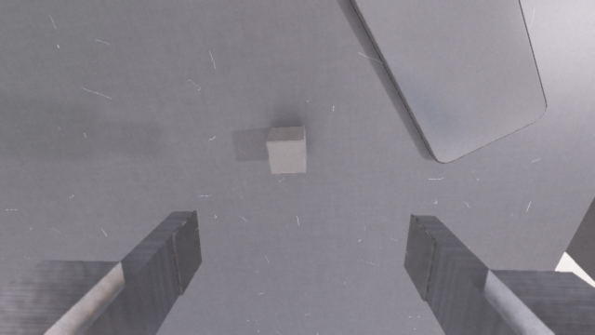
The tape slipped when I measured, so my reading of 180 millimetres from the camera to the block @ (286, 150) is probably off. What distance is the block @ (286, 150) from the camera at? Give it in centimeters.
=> 17.9 cm
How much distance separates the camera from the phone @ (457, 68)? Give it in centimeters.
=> 16.3 cm
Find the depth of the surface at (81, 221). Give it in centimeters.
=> 25.9 cm
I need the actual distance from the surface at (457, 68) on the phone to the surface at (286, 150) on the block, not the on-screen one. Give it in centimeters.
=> 11.4 cm
